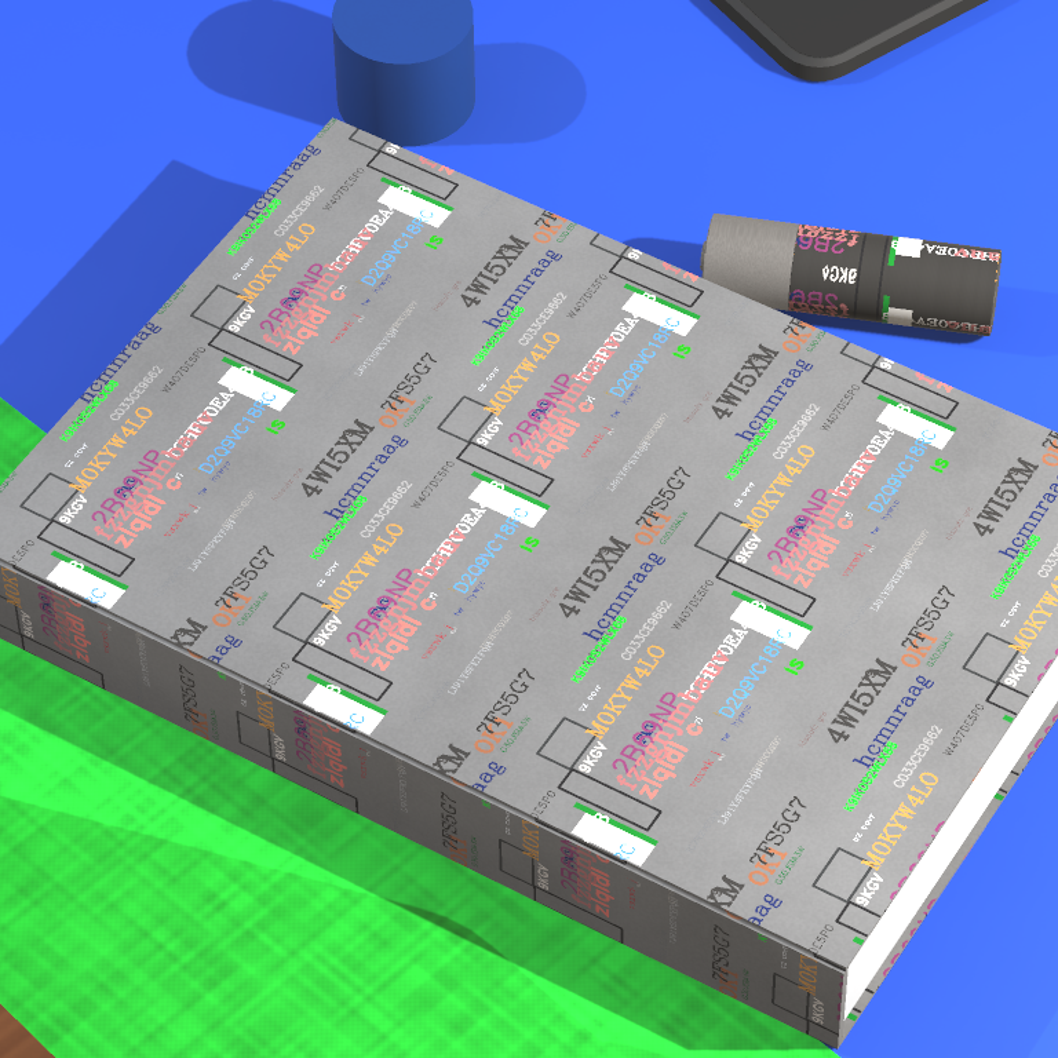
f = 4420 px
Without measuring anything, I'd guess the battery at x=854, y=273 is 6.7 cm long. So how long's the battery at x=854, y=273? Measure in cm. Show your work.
Distance ≈ 105.1 cm
Edges: (702, 255), (996, 293)
Size in the image = √((996 - 702)² + (293 - 255)²) = 296 px
Real size = distance × size in the image / focal length = 105.1 × 296 / 4420 = 7.0 cm
